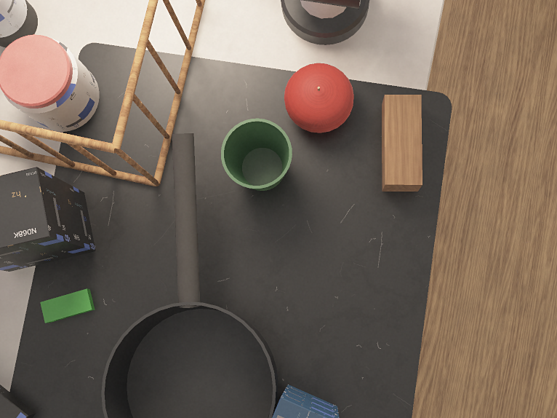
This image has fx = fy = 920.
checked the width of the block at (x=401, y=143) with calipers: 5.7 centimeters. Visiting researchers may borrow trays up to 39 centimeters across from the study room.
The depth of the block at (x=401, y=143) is 134.1 centimeters.
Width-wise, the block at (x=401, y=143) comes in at 5.7 centimeters.
